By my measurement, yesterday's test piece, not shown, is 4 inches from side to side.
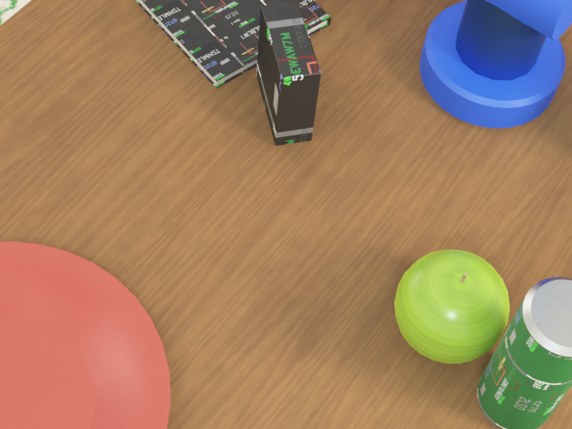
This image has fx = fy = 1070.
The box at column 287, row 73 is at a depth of 30 inches.
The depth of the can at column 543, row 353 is 25 inches.
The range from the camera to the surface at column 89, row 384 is 28 inches.
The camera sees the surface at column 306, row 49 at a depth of 31 inches.
